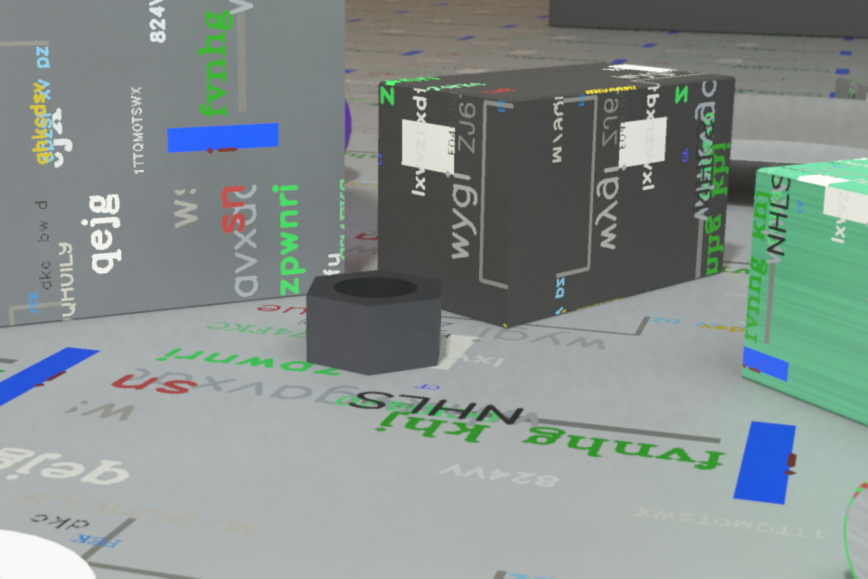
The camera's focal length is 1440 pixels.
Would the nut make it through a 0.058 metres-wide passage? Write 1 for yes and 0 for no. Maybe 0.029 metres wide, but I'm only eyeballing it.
1

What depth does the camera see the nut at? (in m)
Approx. 0.406 metres

